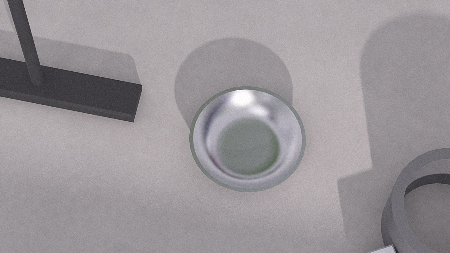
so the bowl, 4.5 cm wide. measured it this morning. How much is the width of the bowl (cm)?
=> 4.5 cm
